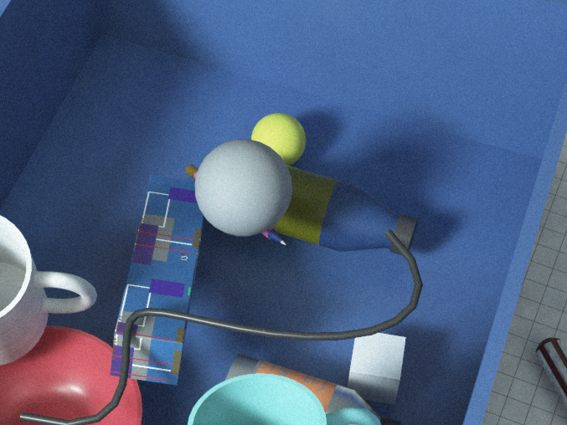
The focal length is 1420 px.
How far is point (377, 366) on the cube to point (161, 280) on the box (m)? About 0.162 m.
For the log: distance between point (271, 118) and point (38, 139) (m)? The distance is about 0.187 m.
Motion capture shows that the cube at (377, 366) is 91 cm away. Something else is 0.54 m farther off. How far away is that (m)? Going by the figure you gave, it's 1.45 m.
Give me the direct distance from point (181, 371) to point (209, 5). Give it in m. Straight line: 0.283 m.
